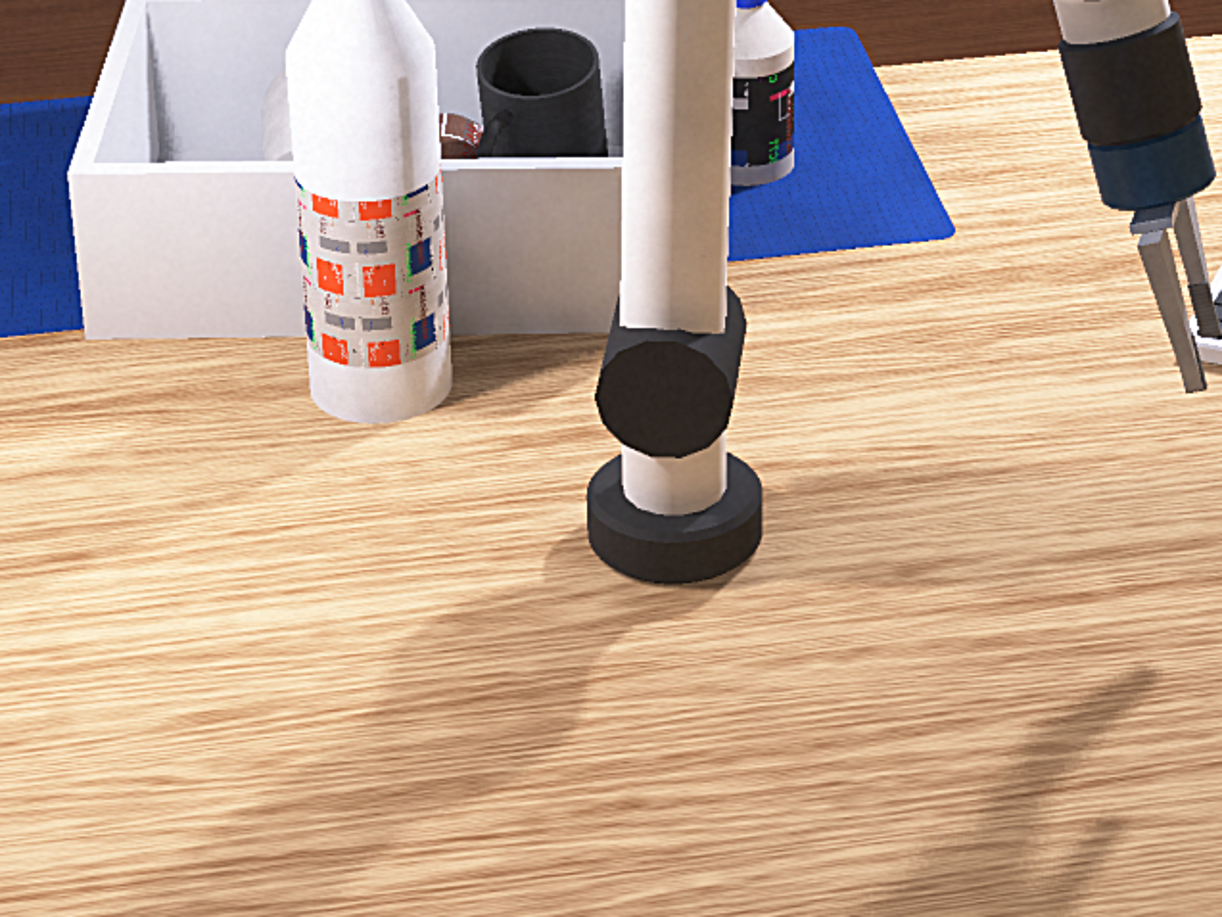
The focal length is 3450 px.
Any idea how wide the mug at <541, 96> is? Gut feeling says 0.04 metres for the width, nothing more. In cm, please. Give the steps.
Distance: about 223.2 cm
Edges: (481, 94), (601, 91)
Apparent size = sqrt((601 - 481)^2 + (94 - 91)^2) = 120 px
True size = distance * apparent size / focal length = 223.2 * 120 / 3450 = 7.8 cm
